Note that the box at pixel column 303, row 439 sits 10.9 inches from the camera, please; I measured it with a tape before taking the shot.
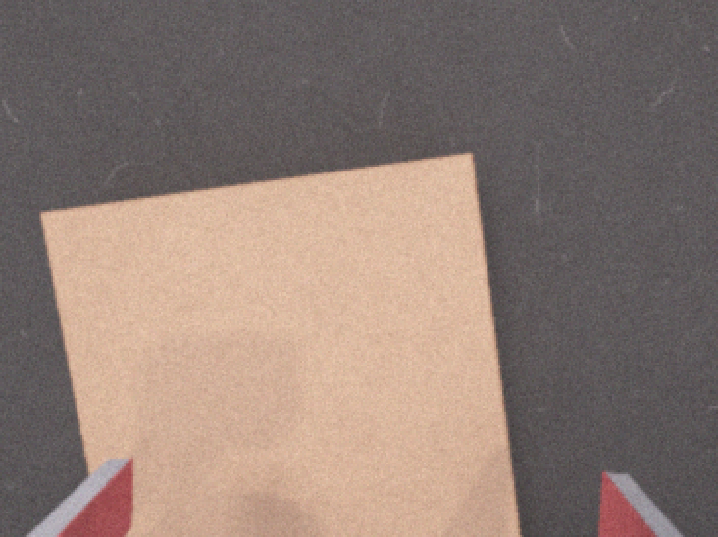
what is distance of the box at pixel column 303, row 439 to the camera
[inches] It's 10.9 inches, as stated.
